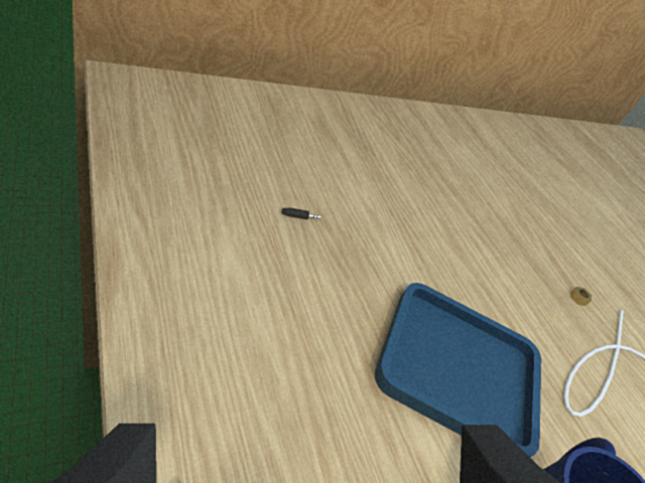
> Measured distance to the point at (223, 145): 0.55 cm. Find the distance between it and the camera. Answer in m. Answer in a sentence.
Roughly 0.552 m. The 0.55 cm figure must have the wrong number or unit.
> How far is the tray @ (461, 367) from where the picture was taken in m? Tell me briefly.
Looks like 0.436 m.
